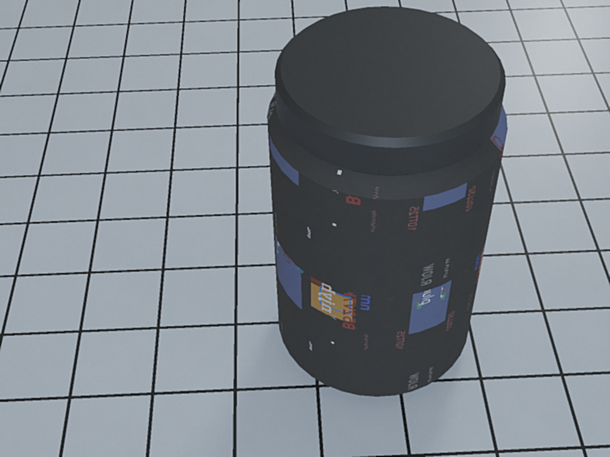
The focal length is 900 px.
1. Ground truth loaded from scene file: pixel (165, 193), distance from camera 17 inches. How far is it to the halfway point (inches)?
8.5 inches
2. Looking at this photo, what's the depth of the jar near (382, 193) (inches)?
10.5 inches
